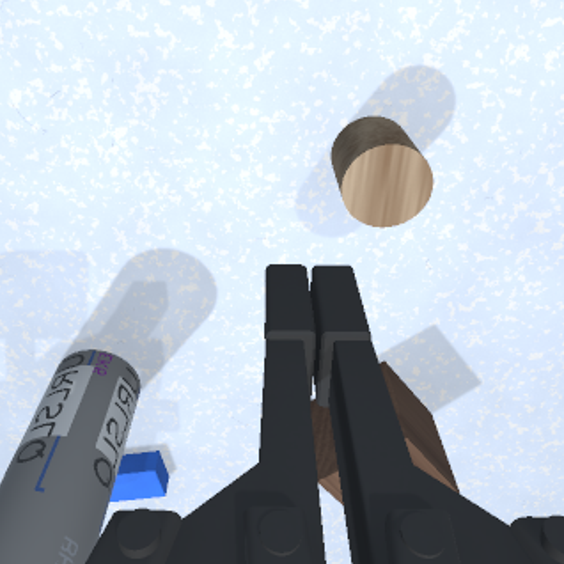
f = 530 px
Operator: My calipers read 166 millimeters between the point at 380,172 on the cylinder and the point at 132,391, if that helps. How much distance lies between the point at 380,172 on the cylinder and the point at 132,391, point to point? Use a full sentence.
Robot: From the point at 380,172 on the cylinder to the point at 132,391 it is 166 millimeters.
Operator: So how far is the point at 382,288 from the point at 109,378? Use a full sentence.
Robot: The point at 382,288 and the point at 109,378 are 138 millimeters apart.
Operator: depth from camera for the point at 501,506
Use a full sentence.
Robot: The range from the camera to the point at 501,506 is 350 millimeters.
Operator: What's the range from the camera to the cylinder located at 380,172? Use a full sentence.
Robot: Seen from the camera, the cylinder located at 380,172 lies at a depth of 186 millimeters.
